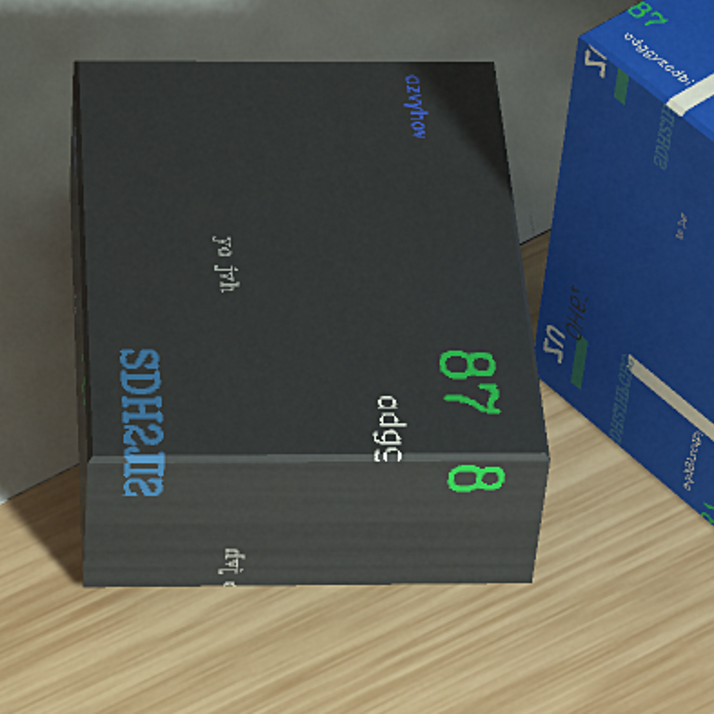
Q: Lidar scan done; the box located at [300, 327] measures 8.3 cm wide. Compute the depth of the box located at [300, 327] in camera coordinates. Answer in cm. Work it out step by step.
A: Real size = 8.3 cm (your figure)
Endpoints: (74, 325), (529, 320)
Size in the image = √((529 − 74)² + (325 − 320)²) = 455 px
Focal length ≈ 4210 px
Distance from the camera = focal length × real size ÷ size in the image = 4210 × 8.3 ÷ 455 = 76.8 cm
